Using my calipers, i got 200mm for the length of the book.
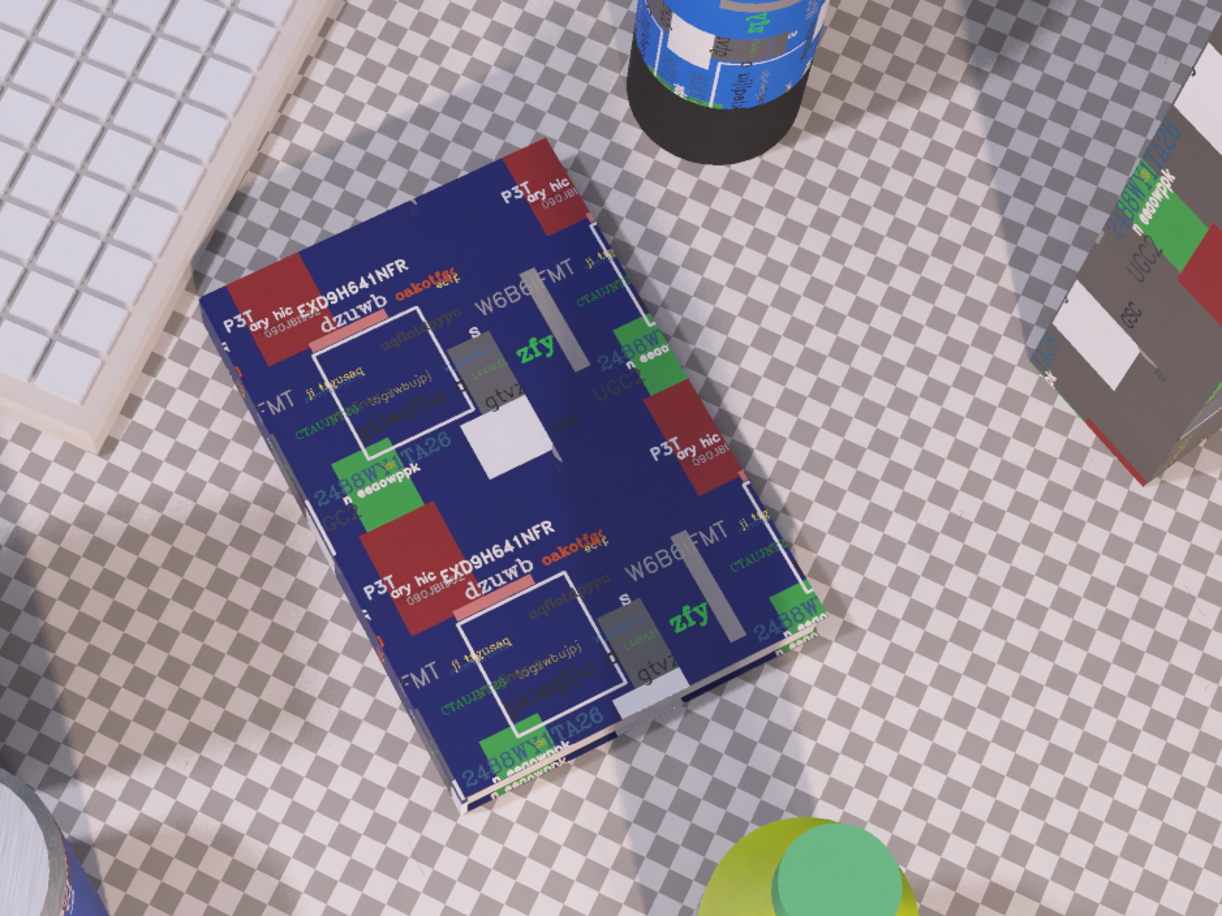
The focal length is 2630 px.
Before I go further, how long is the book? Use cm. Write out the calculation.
Real size ≈ 20.0 cm, as given
Answer: 20.0 cm
